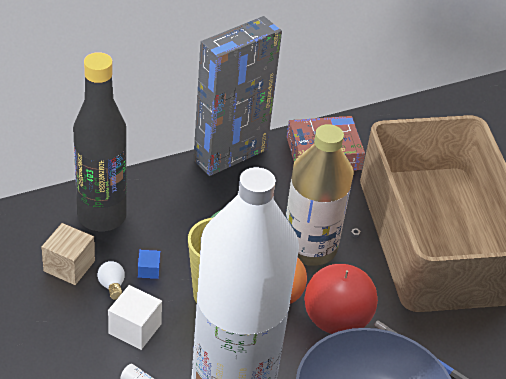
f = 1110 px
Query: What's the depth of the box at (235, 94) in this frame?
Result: 1.32m
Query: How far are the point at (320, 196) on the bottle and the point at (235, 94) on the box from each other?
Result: 0.19m
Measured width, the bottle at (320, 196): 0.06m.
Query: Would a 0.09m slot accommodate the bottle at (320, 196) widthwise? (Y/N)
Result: Y
